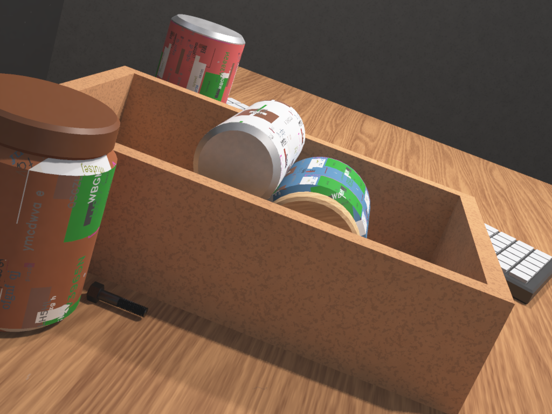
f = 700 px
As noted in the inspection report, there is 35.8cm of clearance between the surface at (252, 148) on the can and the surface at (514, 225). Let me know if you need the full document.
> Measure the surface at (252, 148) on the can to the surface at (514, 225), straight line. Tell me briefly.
Straight line: 35.8cm.
